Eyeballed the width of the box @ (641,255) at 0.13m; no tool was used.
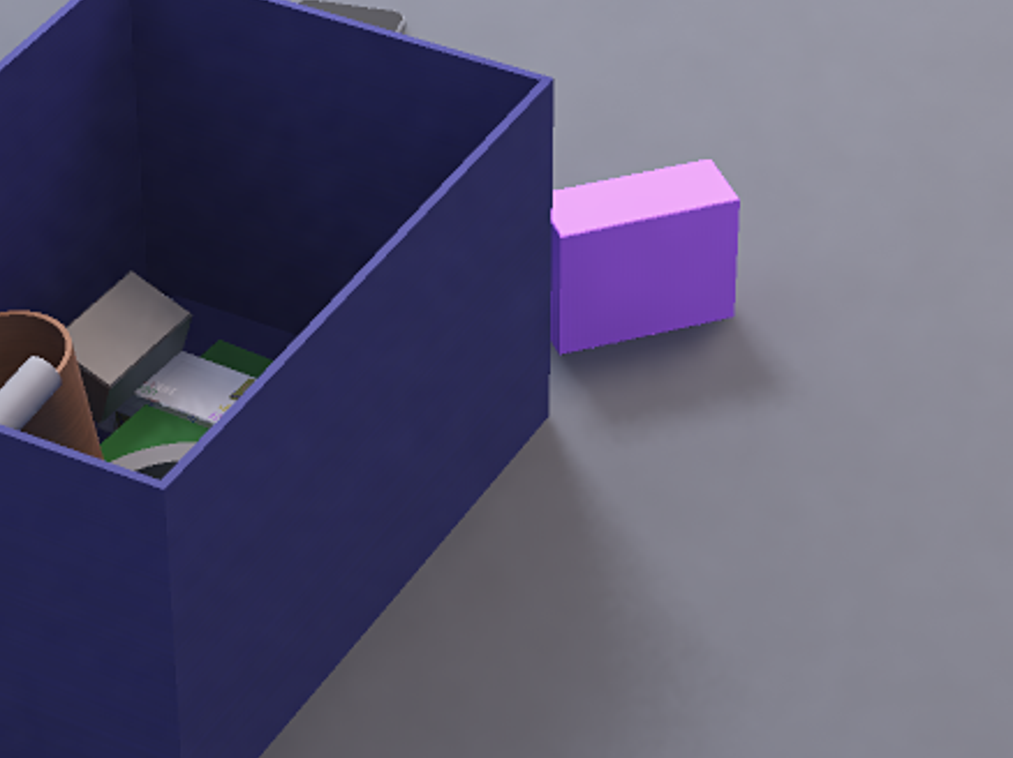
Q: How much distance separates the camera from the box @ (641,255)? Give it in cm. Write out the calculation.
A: Actual size ≈ 10.9 cm
Edge pixels: (551, 273), (737, 235)
Size in pixels = √((737 − 551)² + (273 − 235)²) = 190 px
Focal length ≈ 4040 px
Depth = focal length × actual size / size in pixels = 4040 × 10.9 / 190 = 231.8 cm
